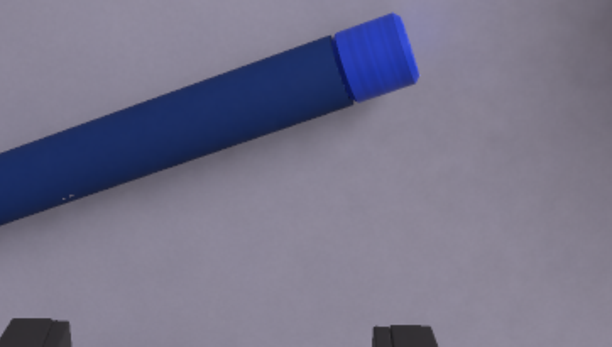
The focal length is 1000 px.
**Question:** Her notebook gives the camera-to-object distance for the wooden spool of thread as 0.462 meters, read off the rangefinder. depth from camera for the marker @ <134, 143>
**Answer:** 0.165 meters

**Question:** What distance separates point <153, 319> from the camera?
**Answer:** 0.193 meters

